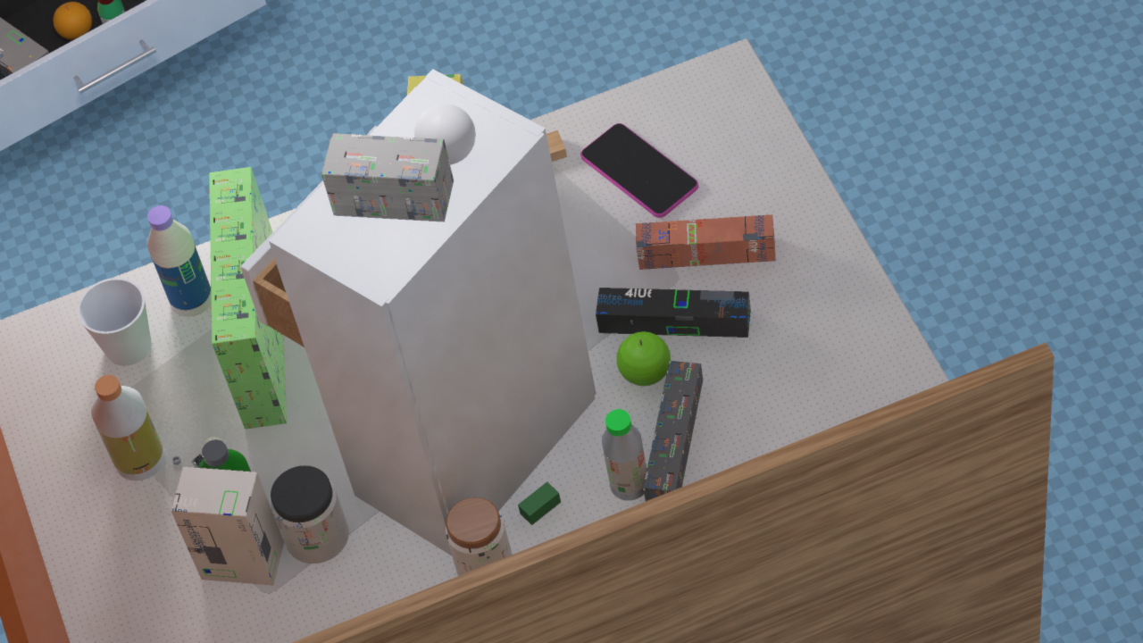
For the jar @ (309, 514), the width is 0.08 m.
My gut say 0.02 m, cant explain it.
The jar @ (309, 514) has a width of 0.08 m.
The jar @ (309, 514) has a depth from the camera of 3.25 m.
